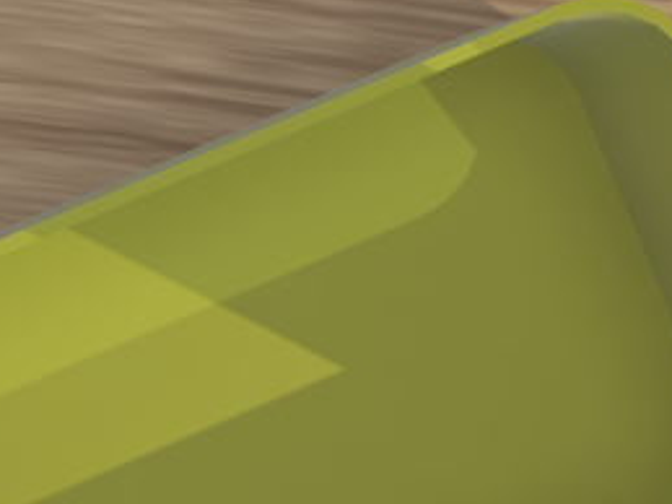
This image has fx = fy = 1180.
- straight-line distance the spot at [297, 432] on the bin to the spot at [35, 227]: 14 cm
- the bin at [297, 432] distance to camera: 42 cm
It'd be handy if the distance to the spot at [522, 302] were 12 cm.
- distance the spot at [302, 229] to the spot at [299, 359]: 5 cm
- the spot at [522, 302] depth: 44 cm
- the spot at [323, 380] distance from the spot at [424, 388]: 4 cm
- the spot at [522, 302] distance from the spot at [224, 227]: 11 cm
